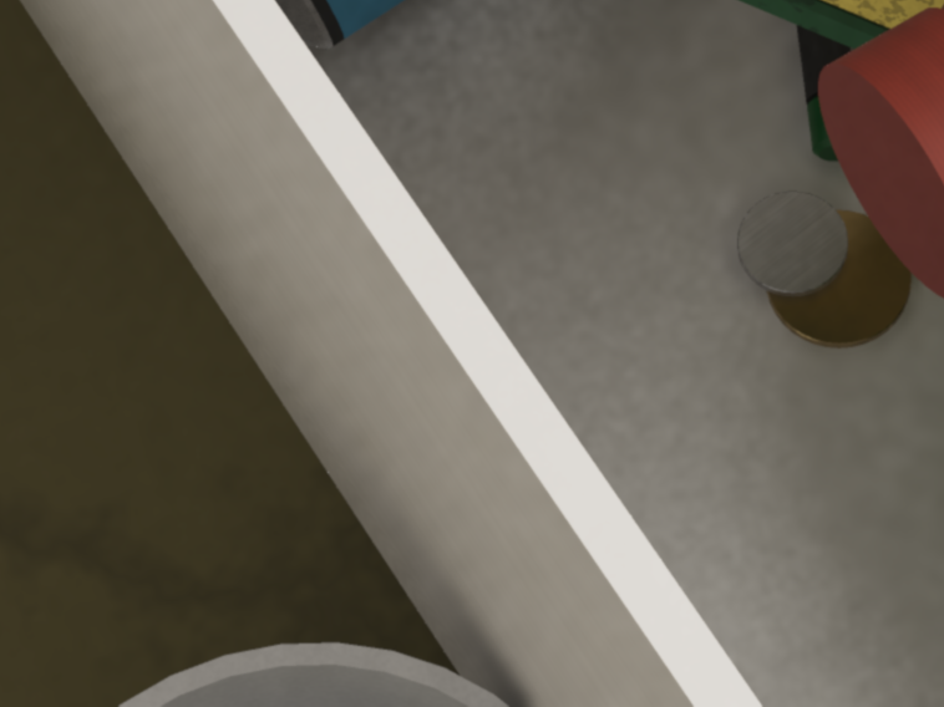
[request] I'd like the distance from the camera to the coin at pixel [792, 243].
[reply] 524 mm
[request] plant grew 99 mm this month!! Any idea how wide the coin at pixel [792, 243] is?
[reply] 18 mm
